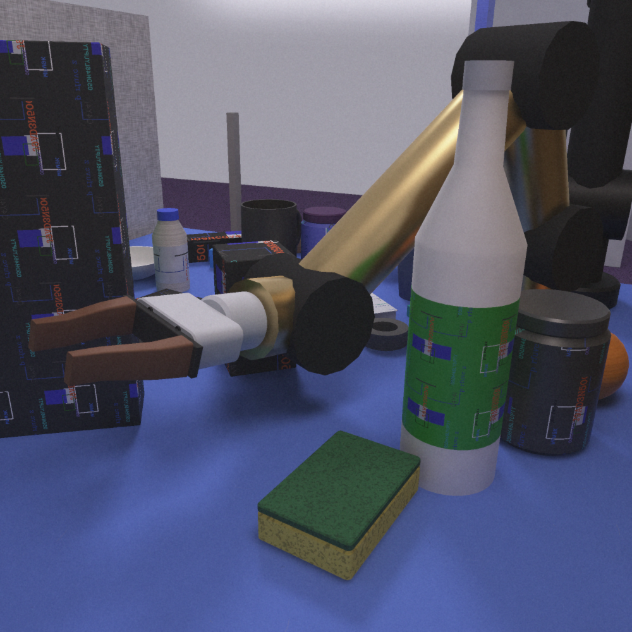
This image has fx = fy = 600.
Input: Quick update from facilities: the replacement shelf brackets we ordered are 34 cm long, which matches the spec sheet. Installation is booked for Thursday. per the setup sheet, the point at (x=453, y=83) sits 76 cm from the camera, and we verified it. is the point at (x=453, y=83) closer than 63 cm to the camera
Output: No
